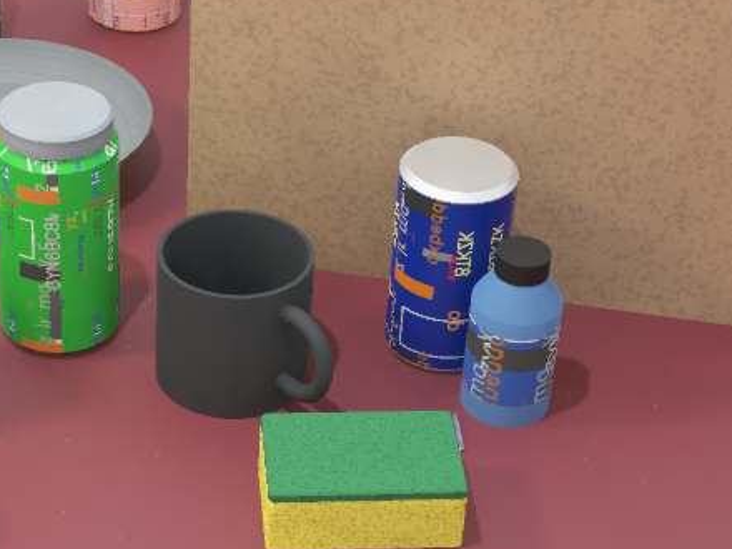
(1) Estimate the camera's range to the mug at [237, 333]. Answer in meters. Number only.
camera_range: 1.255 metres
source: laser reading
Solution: 1.255
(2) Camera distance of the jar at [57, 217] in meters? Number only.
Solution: 1.267
